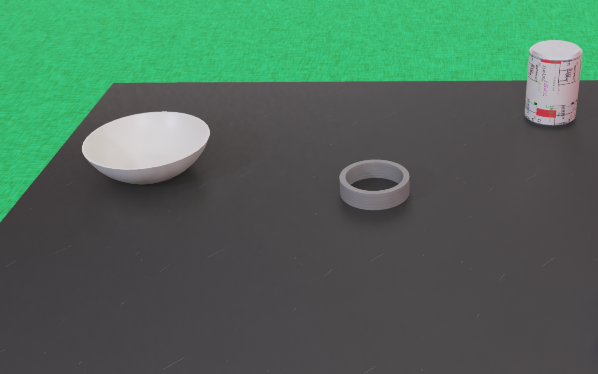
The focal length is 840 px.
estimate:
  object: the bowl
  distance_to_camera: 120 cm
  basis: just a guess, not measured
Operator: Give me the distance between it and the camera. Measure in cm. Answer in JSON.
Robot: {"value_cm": 124.7}
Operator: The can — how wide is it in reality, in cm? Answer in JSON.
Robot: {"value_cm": 7.2}
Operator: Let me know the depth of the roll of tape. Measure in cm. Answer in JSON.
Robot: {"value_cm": 106.2}
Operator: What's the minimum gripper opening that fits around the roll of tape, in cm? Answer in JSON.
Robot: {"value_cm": 8.9}
